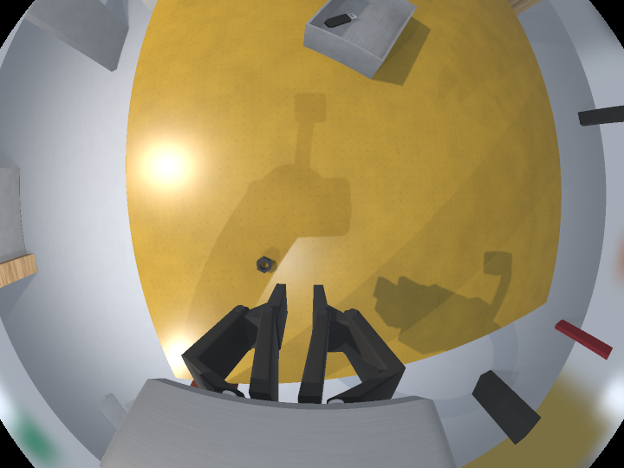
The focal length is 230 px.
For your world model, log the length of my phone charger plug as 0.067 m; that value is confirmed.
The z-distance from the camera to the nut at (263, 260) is 0.249 m.
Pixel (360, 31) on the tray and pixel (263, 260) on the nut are 0.33 m apart.
